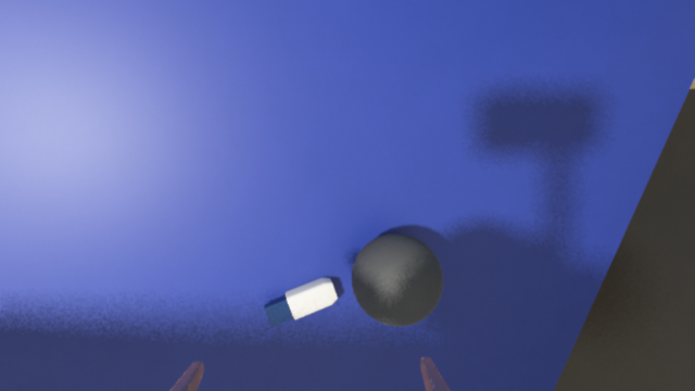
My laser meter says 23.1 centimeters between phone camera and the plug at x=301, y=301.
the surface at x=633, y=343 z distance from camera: 53.7 centimeters.
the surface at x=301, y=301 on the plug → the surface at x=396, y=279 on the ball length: 6.7 centimeters.
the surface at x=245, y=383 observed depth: 24.6 centimeters.
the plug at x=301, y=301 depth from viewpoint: 23.1 centimeters.
